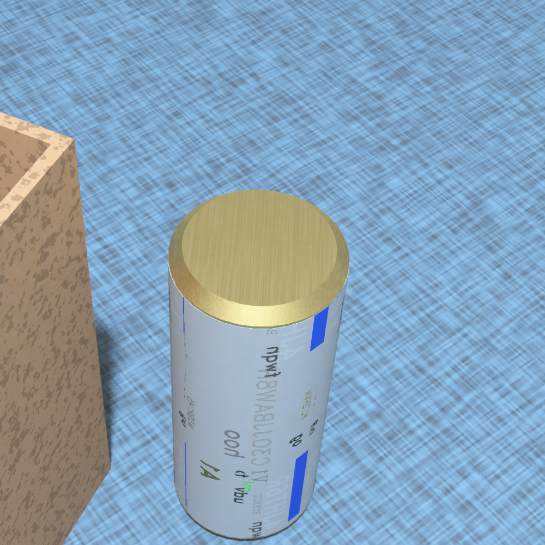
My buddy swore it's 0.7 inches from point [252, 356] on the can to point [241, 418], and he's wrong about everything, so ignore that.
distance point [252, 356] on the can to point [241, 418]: 1.3 inches.
